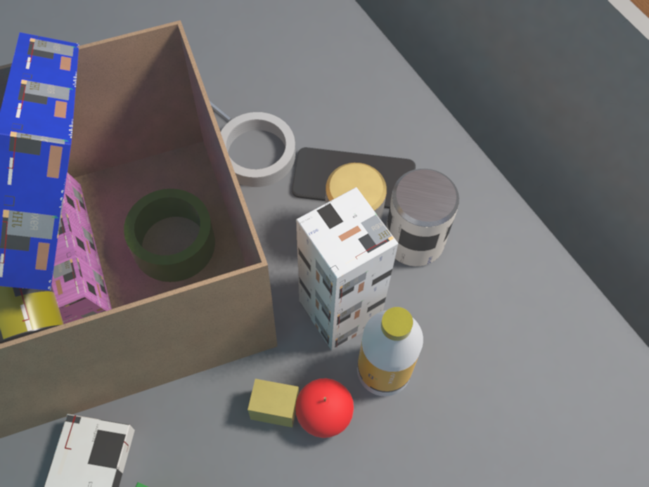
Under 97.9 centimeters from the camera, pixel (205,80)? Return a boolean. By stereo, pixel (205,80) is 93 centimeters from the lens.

true

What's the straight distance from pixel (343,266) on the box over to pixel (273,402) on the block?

I get 17.3 centimeters.

